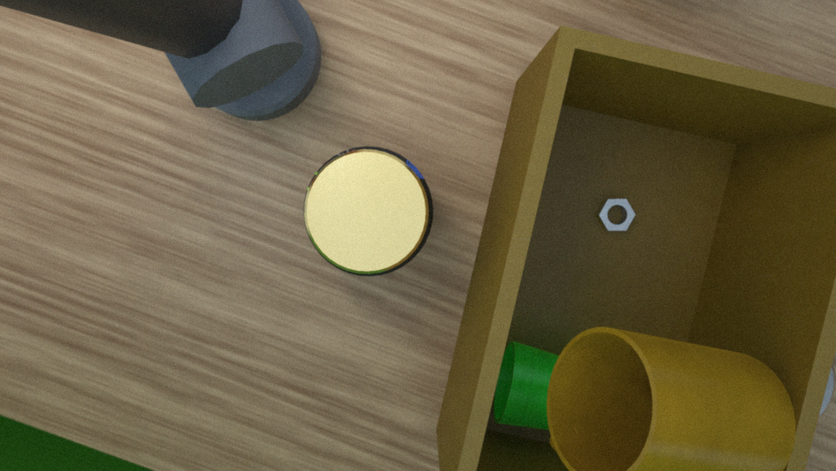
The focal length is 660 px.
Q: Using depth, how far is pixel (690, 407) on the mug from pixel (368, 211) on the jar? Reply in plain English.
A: A string stretched from pixel (690, 407) on the mug to pixel (368, 211) on the jar would measure 220 millimetres.
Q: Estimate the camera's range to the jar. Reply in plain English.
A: The range from the camera to the jar is 428 millimetres.
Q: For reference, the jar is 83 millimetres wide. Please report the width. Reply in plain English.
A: In reality, the jar is 83 millimetres wide.
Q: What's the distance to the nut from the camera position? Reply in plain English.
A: The range from the camera to the nut is 541 millimetres.
